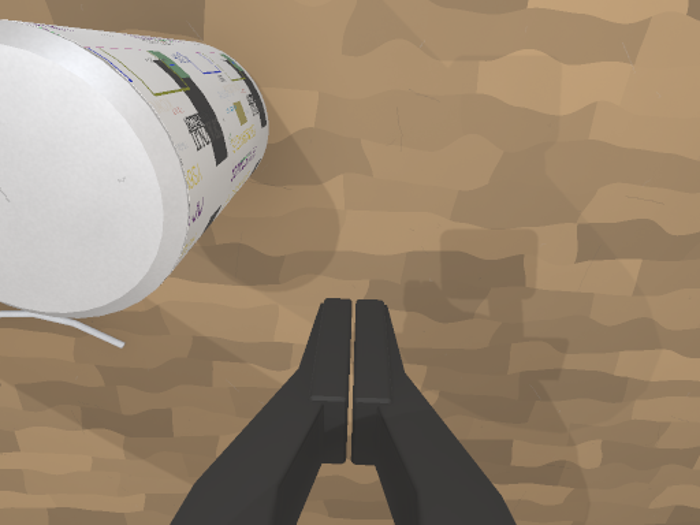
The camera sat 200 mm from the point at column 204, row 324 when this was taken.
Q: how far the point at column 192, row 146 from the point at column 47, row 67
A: roughly 24 mm
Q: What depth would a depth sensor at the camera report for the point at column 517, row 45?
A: roughly 153 mm
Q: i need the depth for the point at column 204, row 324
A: 200 mm
